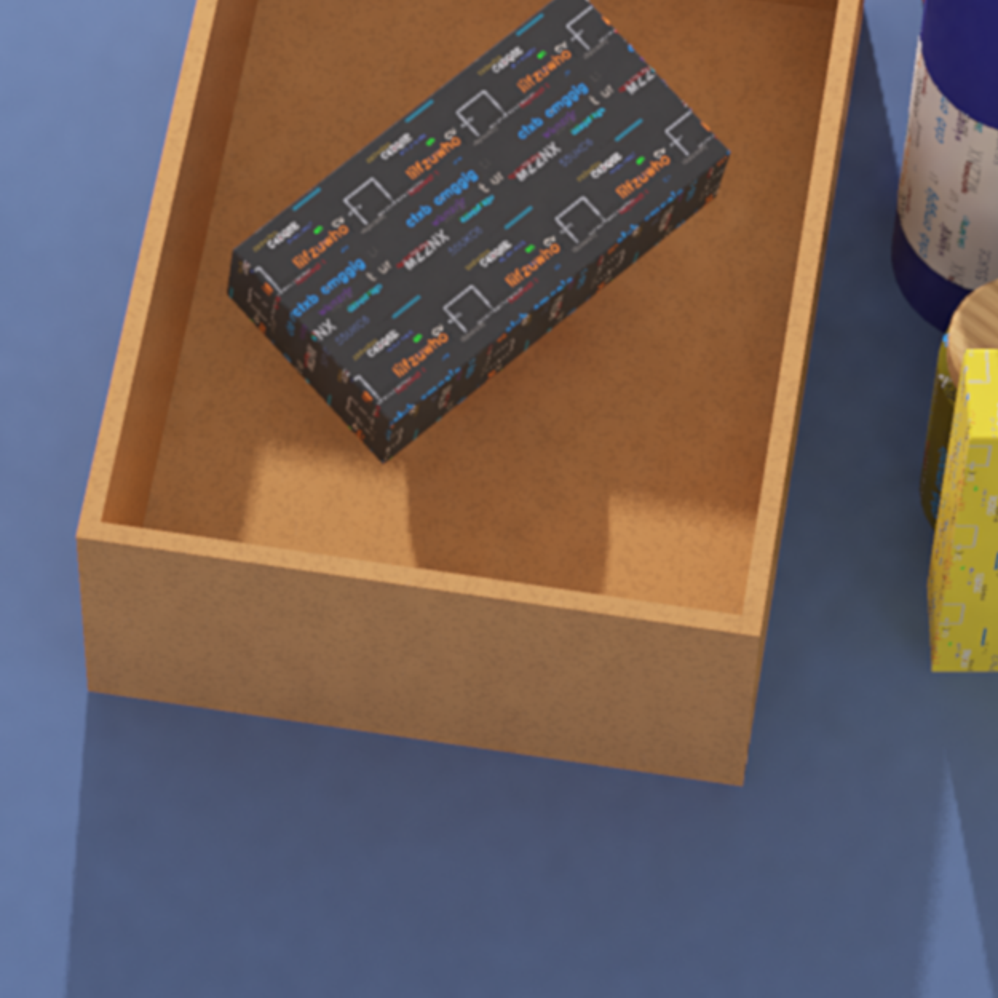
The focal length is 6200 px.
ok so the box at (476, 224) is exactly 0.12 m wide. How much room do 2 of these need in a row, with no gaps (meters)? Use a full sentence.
That comes to 0.24 m.

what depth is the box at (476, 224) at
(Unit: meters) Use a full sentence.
Relative to the camera, the box at (476, 224) sits at a depth of 2.88 m.

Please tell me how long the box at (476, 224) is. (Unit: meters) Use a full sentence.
The span of the box at (476, 224) along its longest direction is 0.22 m.

